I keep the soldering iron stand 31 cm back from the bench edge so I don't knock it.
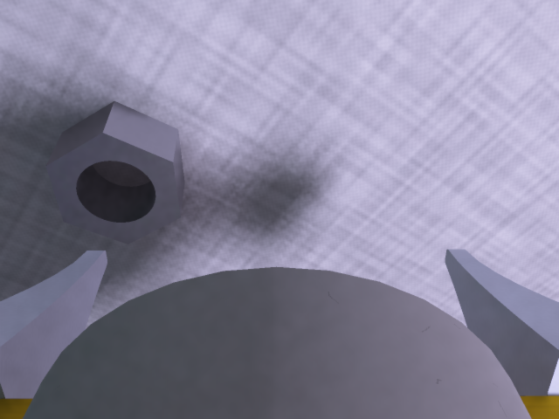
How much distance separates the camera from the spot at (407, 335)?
6 cm

